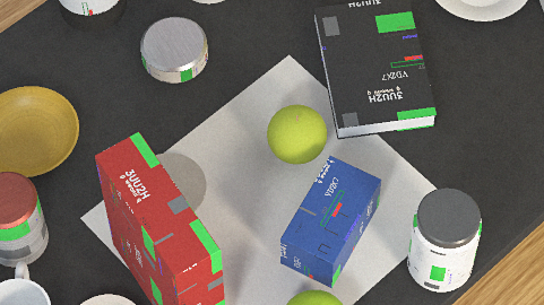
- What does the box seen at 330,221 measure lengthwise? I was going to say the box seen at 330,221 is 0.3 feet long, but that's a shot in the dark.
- The longest visible dimension of the box seen at 330,221 is 0.5 feet.
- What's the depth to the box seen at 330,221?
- The box seen at 330,221 is at a depth of 6 feet.
